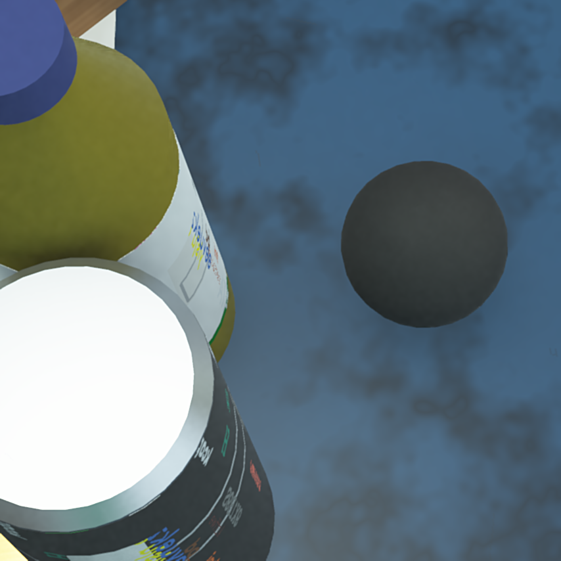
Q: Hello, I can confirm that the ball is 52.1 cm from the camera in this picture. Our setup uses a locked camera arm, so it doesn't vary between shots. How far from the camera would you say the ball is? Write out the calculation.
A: Distance from the camera = 52.1 cm (from the question)
So the depth is 52.1 cm.
